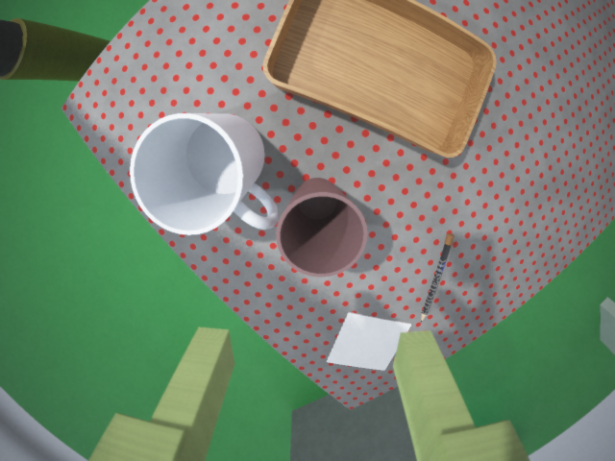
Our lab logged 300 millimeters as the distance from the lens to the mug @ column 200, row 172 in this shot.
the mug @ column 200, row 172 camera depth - 300 millimeters
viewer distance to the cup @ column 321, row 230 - 297 millimeters
